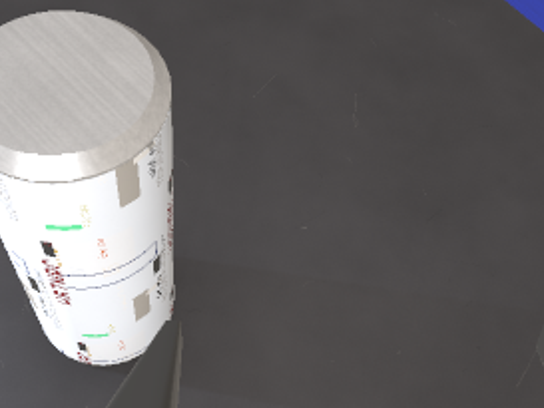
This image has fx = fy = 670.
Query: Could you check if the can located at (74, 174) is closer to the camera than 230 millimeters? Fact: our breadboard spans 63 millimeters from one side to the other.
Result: yes
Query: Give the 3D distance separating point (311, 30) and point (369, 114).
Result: 62 millimeters
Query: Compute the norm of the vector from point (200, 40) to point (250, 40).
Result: 26 millimeters
